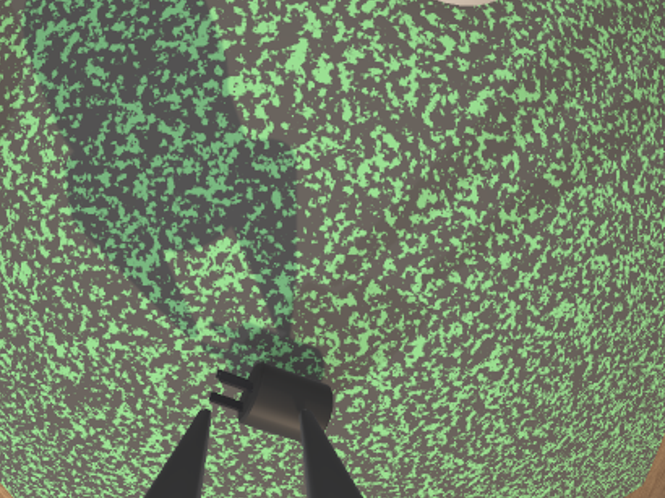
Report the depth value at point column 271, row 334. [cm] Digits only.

18.9

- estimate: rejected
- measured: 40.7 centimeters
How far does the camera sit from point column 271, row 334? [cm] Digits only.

40.7

